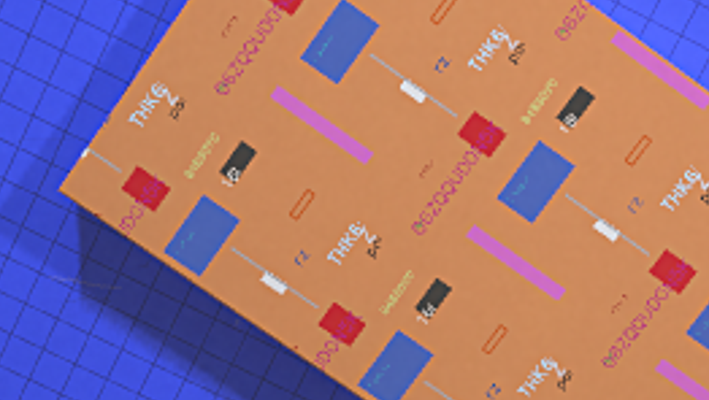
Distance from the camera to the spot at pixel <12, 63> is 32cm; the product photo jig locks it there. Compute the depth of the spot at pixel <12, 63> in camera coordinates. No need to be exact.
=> 32cm
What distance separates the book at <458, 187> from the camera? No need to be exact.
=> 30cm
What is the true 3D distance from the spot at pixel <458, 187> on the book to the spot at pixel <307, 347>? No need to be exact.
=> 6cm
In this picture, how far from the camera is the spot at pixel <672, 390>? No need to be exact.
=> 31cm
